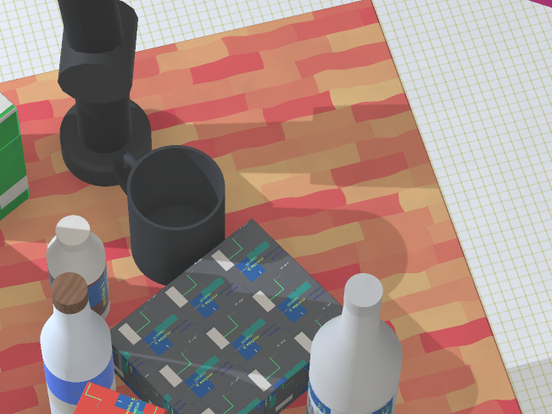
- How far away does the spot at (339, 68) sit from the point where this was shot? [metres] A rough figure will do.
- 2.3 meters
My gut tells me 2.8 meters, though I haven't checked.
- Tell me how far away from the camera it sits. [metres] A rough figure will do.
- 2.3 meters
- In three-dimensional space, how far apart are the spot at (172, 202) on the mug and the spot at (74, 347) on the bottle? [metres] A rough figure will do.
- 0.3 meters
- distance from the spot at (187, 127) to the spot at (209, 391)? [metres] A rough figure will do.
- 0.3 meters
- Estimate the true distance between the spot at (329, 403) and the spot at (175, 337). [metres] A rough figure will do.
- 0.2 meters
